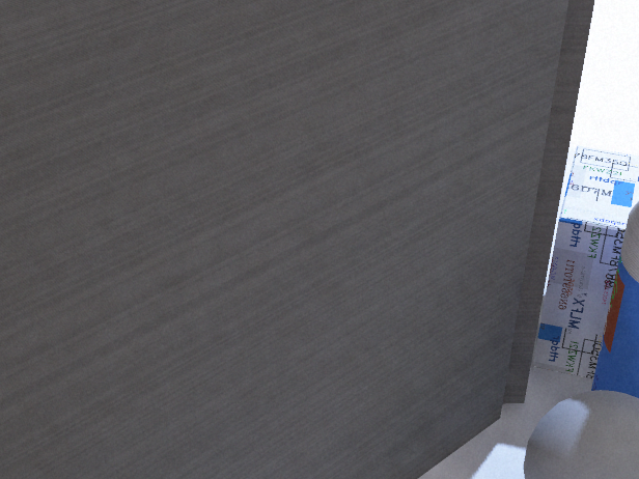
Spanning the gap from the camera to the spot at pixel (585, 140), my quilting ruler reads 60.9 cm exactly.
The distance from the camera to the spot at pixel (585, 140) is 60.9 cm.
